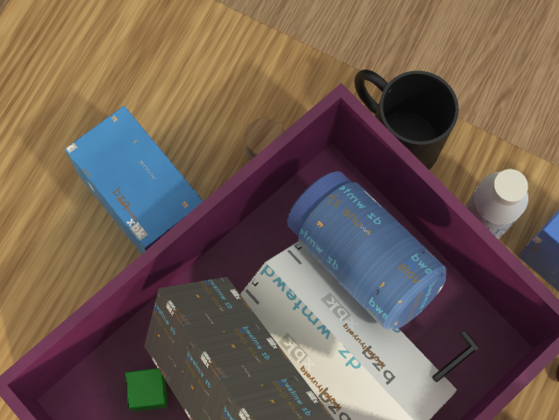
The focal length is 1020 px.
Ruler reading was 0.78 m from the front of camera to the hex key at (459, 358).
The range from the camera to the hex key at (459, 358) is 0.78 m.
